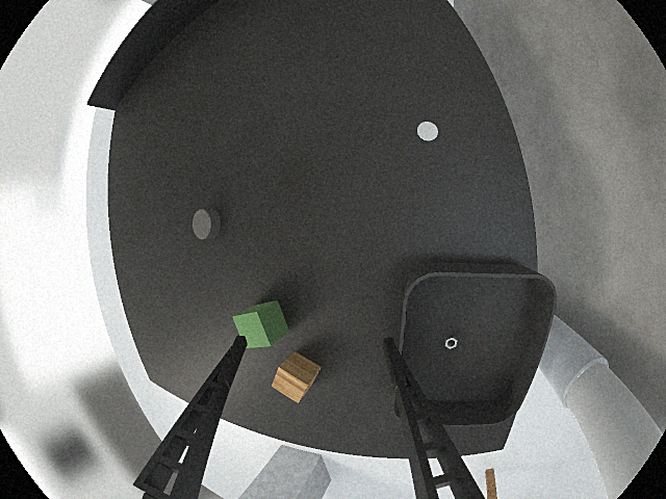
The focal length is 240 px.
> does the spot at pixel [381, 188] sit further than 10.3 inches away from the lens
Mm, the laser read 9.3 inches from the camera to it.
No.
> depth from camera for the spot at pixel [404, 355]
9.7 inches.
